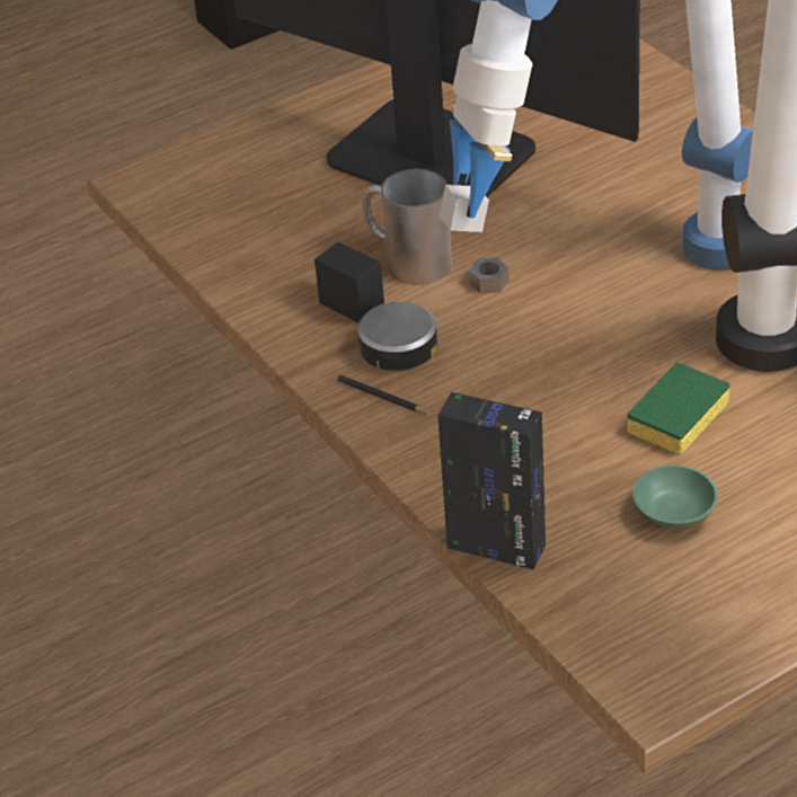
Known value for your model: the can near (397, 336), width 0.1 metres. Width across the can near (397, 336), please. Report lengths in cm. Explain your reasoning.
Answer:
True size = 10.0 cm (your figure)
There's nothing to calculate: the width is 10.0 cm.
